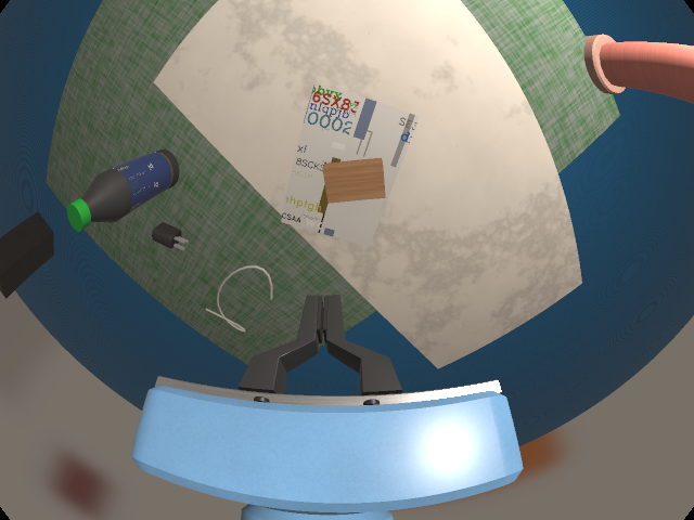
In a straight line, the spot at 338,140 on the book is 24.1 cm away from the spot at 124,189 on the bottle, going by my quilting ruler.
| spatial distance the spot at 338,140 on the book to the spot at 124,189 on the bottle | 24.1 cm |
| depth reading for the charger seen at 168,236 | 32 cm |
